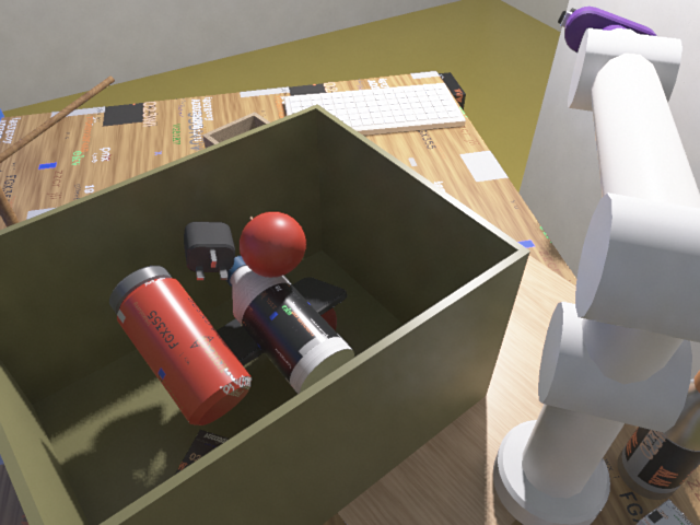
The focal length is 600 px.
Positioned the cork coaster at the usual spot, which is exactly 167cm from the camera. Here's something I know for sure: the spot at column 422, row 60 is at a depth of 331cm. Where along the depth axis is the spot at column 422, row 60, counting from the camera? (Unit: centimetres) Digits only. 331
